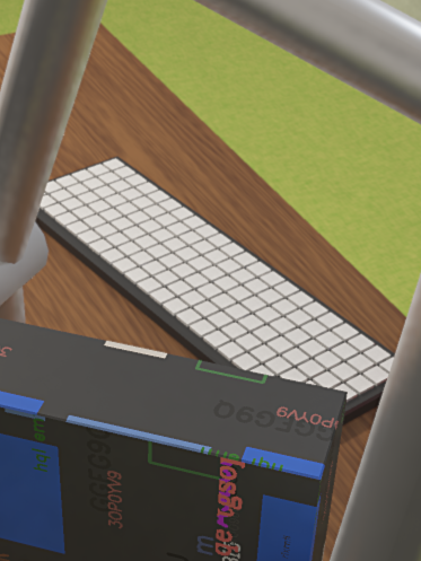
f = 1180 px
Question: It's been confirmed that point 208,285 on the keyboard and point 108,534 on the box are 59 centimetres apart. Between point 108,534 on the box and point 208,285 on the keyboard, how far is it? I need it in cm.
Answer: 59 centimetres

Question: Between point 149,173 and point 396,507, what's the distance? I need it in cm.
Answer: 100.6 centimetres

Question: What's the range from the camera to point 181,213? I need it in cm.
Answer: 129.6 centimetres

